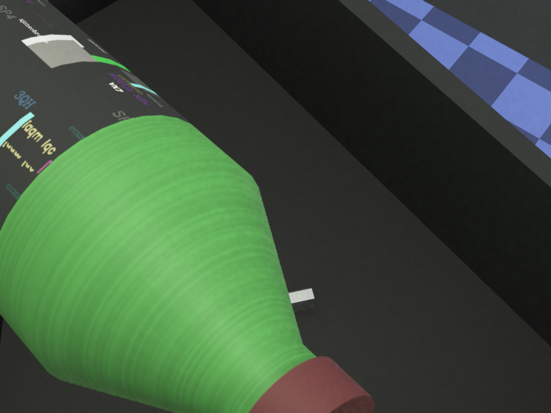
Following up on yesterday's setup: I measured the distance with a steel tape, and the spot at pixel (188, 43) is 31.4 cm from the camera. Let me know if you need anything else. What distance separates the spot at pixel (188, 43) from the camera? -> 31.4 cm
